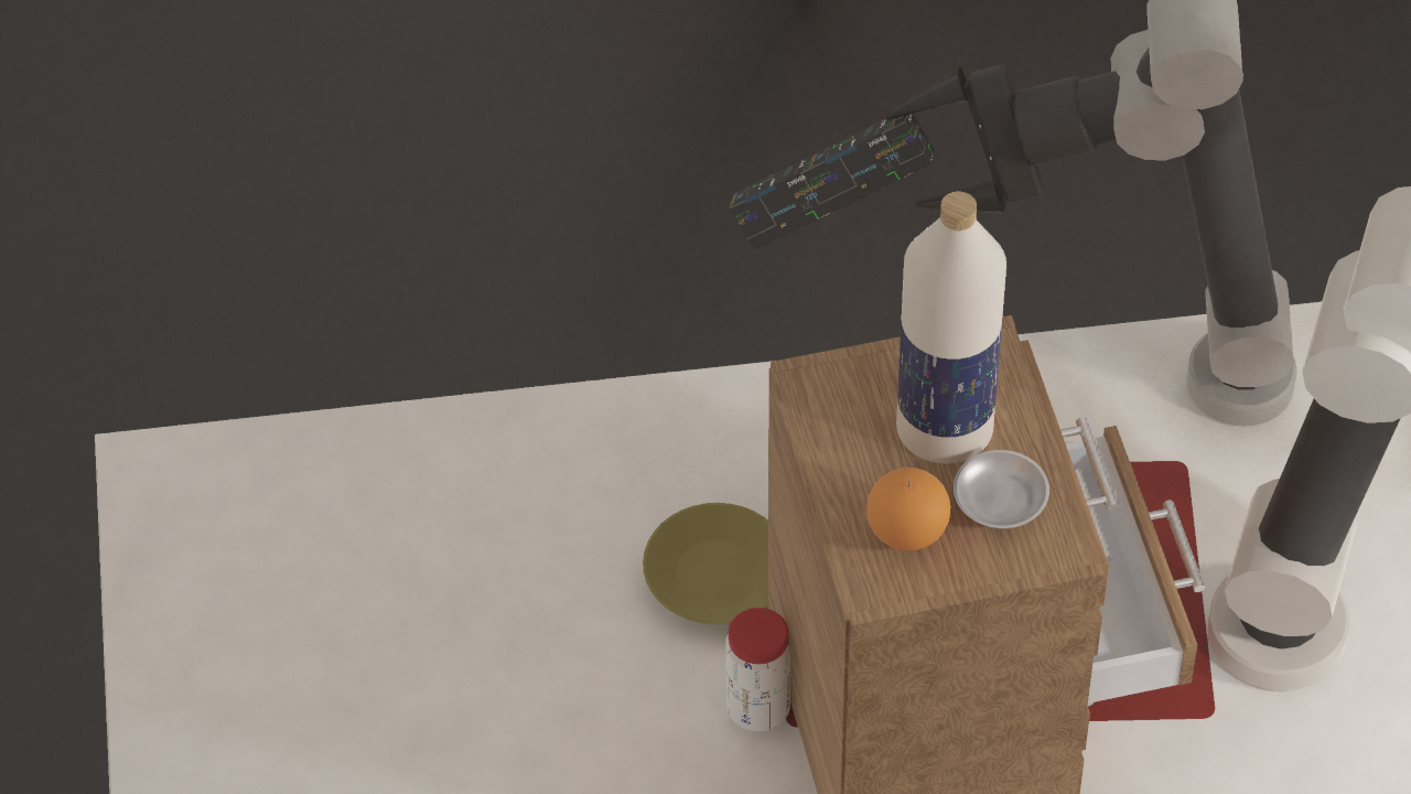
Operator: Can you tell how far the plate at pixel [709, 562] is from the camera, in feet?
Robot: 13 feet.
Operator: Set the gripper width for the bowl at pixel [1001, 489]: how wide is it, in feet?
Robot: 0.3 feet.
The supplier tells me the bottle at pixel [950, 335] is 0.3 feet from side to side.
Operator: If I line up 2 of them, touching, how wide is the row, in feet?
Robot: 0.6 feet.
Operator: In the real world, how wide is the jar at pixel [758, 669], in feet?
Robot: 0.2 feet.
